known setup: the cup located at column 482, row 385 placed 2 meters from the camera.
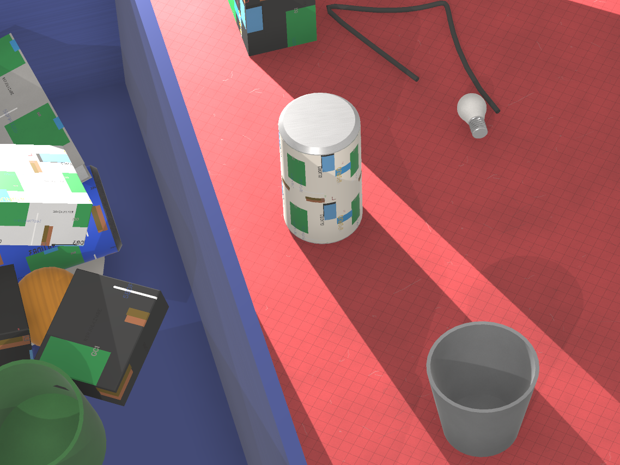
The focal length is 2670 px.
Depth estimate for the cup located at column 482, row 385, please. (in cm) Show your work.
Depth = 200.0 cm (your figure)
There's nothing to calculate: the depth is 200.0 cm.
